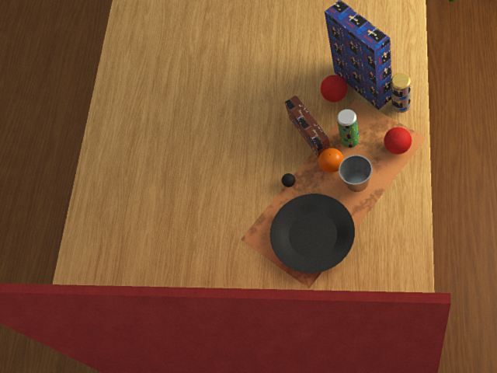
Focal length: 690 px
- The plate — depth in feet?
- Roughly 6.2 feet.
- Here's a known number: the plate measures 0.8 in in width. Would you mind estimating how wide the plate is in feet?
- 0.8 in can't be right. It looks like about 0.8 feet.
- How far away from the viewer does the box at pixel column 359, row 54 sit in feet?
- Roughly 6.1 feet.
